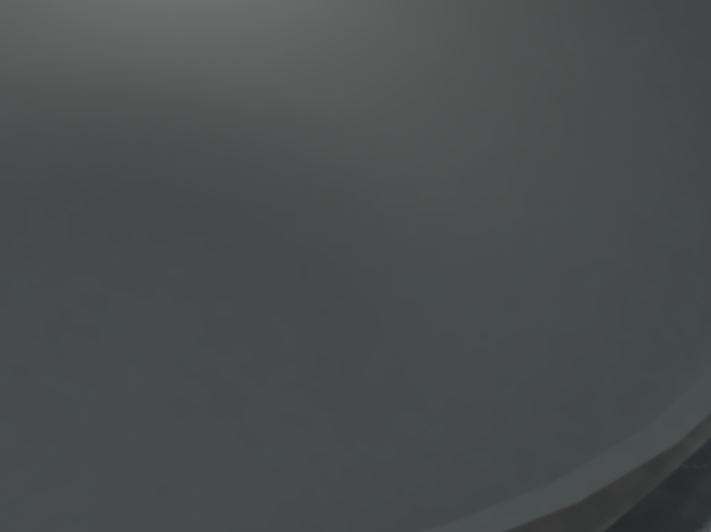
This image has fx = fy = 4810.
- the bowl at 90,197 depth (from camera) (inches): 18
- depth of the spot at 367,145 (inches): 18.2
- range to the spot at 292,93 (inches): 18.4
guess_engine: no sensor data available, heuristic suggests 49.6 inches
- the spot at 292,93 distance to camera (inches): 18.4
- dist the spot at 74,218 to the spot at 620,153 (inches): 2
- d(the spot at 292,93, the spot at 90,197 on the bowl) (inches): 0.9
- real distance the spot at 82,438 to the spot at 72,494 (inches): 0.3
